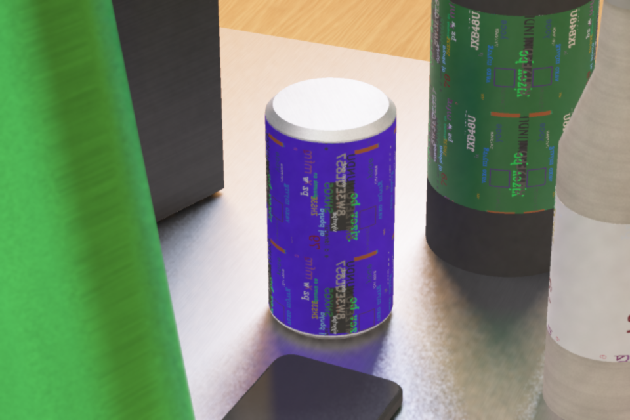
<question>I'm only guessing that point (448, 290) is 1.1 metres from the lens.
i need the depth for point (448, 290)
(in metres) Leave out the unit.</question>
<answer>1.052</answer>
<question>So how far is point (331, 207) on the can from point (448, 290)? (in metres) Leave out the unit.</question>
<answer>0.115</answer>
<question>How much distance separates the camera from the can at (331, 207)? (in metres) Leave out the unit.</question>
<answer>0.967</answer>
